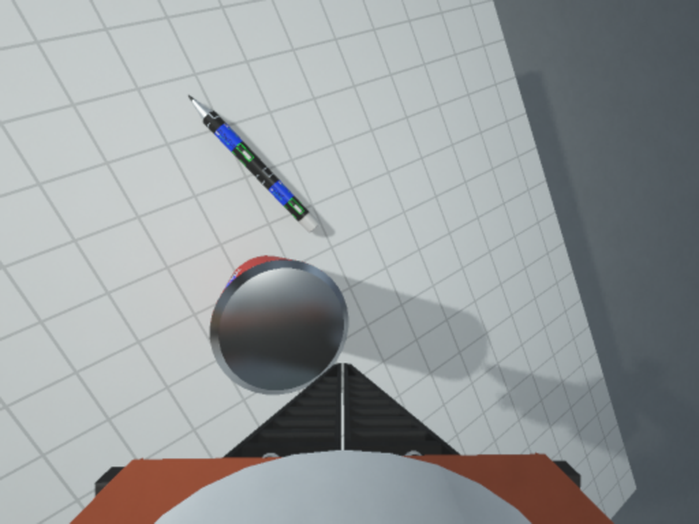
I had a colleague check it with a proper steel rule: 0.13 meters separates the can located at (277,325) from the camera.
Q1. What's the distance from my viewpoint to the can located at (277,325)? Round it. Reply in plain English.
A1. From what you told me, 0.13 meters.

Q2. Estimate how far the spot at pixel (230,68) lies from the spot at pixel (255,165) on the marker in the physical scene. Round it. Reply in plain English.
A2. It comes to 0.08 meters.

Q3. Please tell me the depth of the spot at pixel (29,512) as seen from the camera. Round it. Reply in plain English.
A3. 0.19 meters from the camera.

